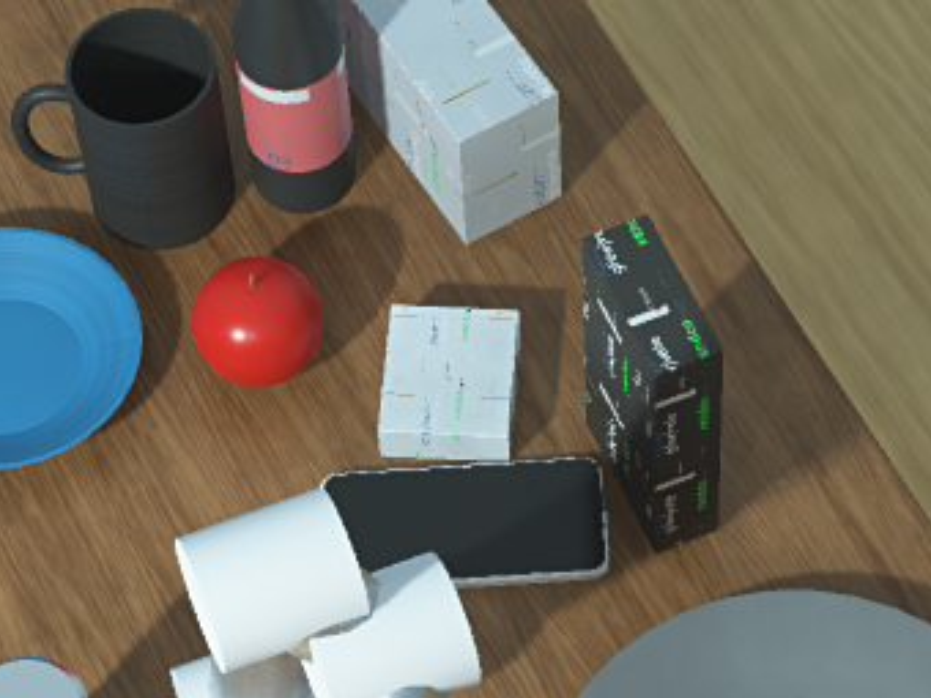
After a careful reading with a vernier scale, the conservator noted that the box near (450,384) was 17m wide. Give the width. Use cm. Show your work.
17m can't be right, so I'll go by the picture.
Distance from the camera: about 210.6 cm
Edge pixels: (384, 379), (515, 386)
Apparent size = sqrt((515 - 384)^2 + (386 - 379)^2) = 131 px
Focal length: about 3830 px
True size = distance from the camera * apparent size / focal length = 210.6 * 131 / 3830 = 7.2 cm
